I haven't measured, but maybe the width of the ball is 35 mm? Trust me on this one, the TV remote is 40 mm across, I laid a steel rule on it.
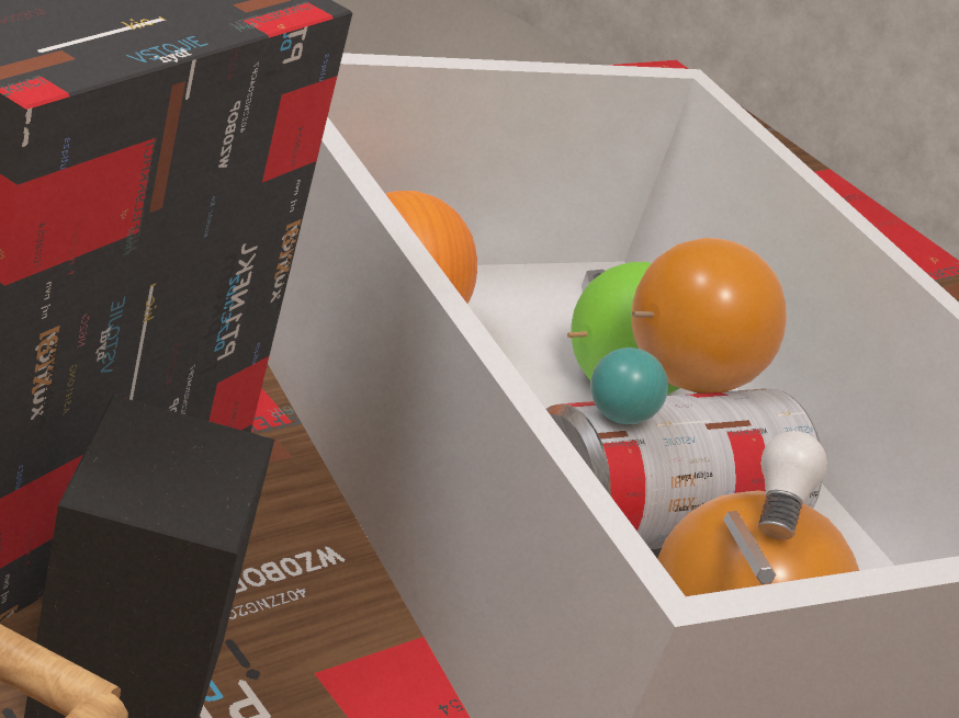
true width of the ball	31 mm.
